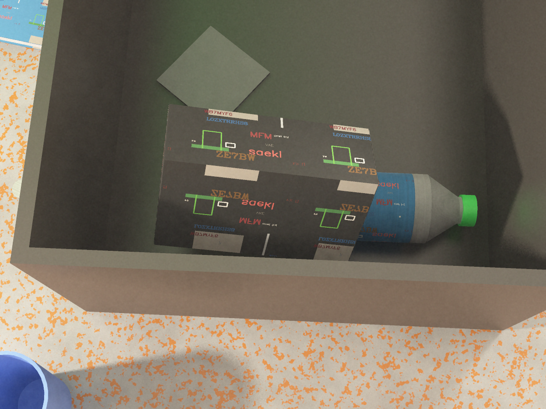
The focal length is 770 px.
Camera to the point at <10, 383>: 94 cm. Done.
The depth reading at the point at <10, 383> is 94 cm.
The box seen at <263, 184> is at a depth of 79.9 cm.
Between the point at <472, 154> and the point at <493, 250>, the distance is 14.4 cm.
